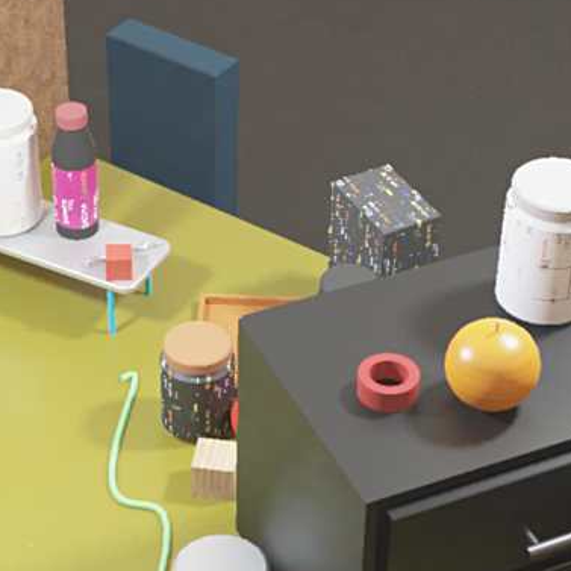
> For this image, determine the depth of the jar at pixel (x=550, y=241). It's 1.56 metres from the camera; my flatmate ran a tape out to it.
1.56 metres
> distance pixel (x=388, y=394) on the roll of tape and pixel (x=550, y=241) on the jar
0.18 metres
